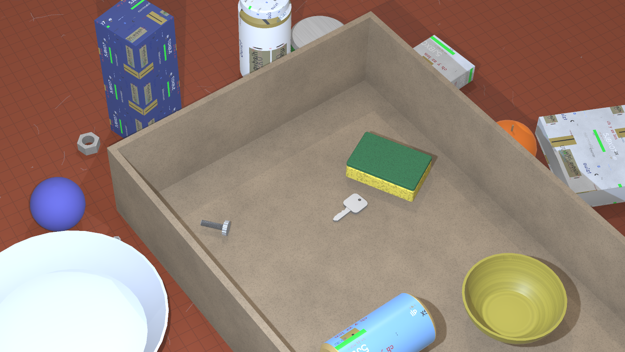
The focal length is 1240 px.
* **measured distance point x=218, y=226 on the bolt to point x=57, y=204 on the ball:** 0.19 m
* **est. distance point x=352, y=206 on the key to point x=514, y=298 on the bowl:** 0.23 m
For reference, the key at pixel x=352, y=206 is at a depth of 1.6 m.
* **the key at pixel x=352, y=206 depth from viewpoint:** 1.6 m
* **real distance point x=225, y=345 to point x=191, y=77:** 0.44 m
